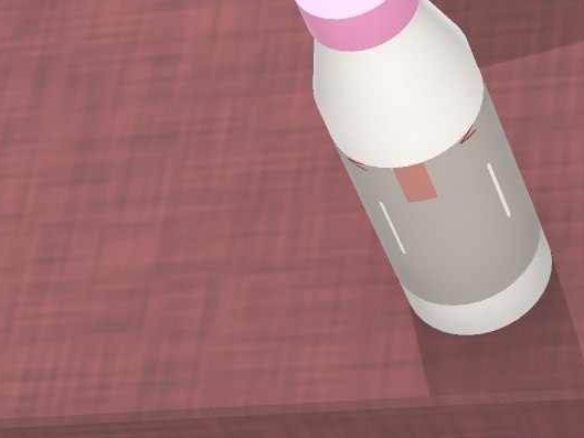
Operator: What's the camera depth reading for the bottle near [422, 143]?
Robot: 788 mm
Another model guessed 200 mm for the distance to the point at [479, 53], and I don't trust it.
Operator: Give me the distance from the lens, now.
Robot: 915 mm
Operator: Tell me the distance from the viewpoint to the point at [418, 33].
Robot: 774 mm
